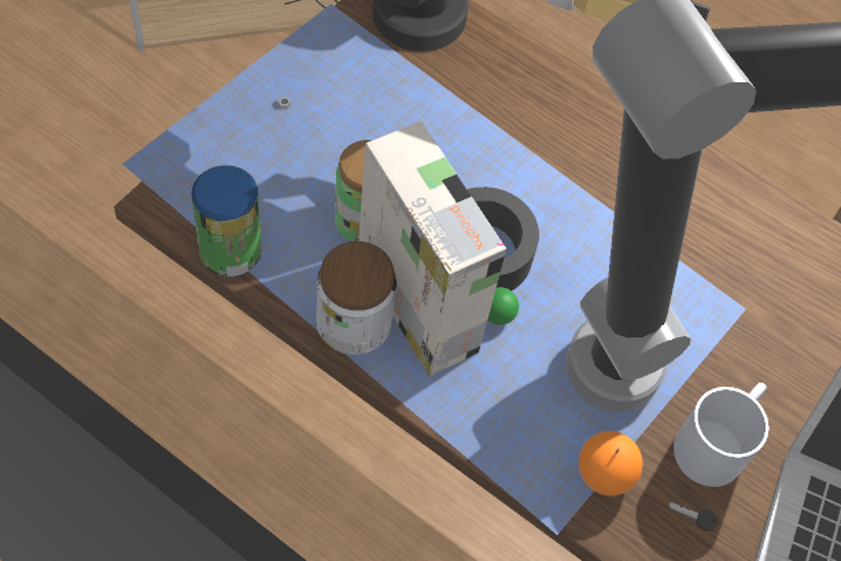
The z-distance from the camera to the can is 121 centimetres.
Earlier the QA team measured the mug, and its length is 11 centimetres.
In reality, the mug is 7 centimetres wide.
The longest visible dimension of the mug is 11 centimetres.
